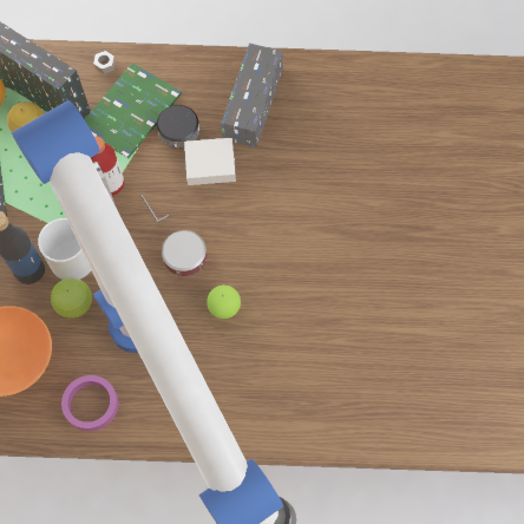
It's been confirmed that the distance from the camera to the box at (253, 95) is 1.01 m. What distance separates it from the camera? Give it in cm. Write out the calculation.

Distance: about 101.0 cm (from the question)
So the depth is 101.0 cm.
